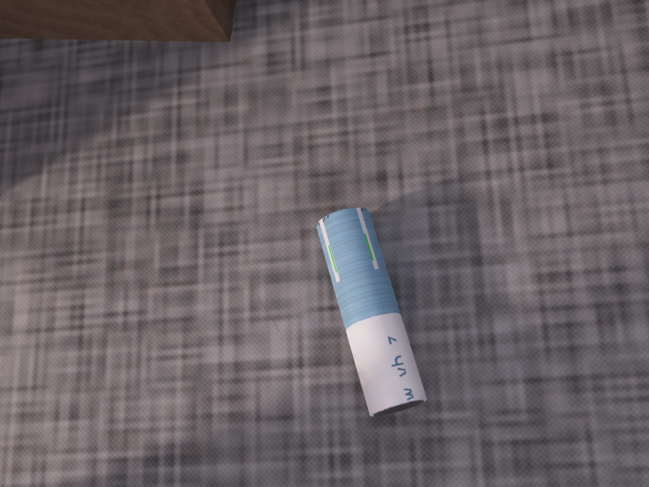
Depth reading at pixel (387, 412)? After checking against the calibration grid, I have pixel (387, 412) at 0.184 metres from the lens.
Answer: 0.184 metres.
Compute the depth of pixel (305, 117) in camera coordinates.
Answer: ~0.215 metres.
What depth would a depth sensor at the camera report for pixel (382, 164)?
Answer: ~0.207 metres.
